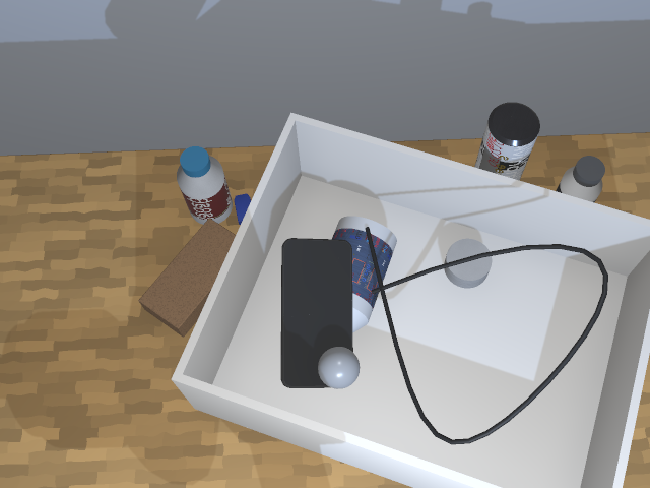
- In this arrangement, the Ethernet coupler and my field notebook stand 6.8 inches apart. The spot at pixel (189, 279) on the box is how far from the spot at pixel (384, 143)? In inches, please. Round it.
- approx. 10 inches
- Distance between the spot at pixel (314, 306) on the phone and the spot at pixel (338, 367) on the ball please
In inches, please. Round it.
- approx. 3 inches
